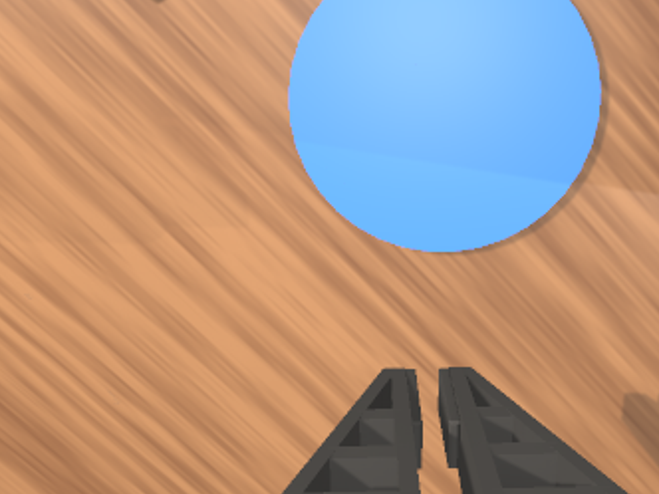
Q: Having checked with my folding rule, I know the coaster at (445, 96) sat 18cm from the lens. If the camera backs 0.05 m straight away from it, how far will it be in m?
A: 0.23 m
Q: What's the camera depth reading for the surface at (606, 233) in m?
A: 0.191 m
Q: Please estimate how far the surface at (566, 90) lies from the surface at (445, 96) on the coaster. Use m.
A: 0.033 m
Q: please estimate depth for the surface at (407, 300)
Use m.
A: 0.207 m
